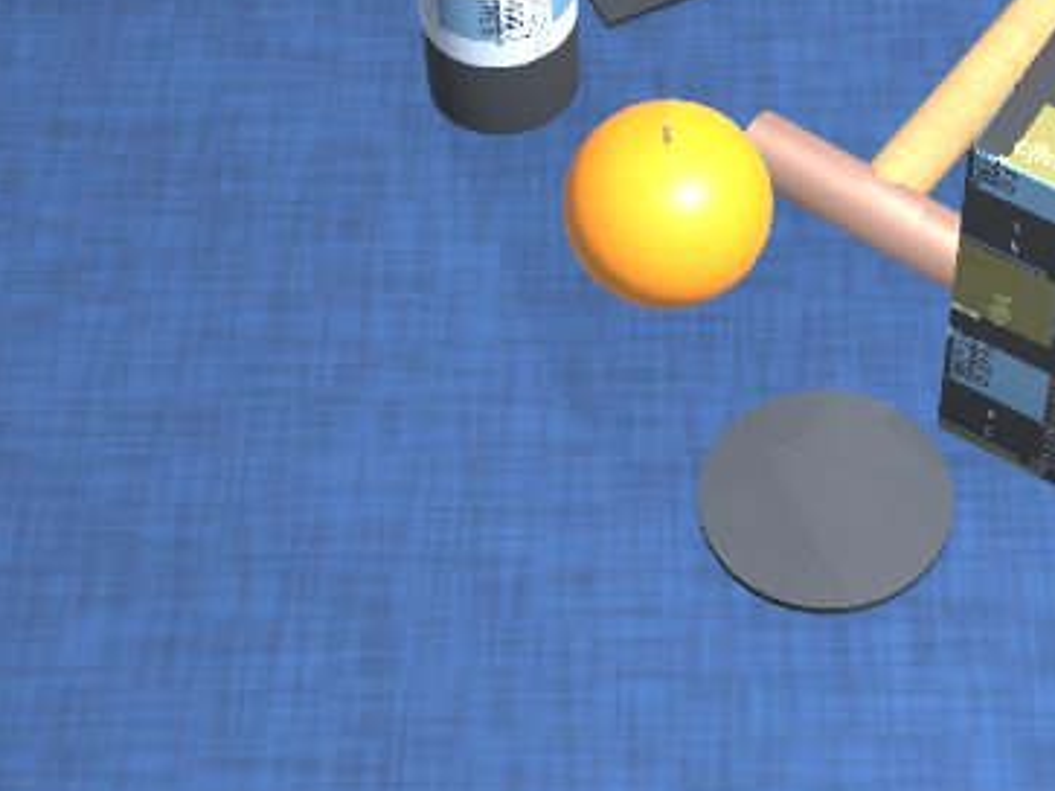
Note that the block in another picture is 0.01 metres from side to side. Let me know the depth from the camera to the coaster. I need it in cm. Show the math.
Real size ≈ 8.8 cm
Edge pixels: (698, 501), (951, 501)
Apparent size = 951 − 698 = 253 px
Focal length ≈ 2800 px
Distance = focal length × real size / apparent size = 2800 × 8.8 / 253 = 97.4 cm
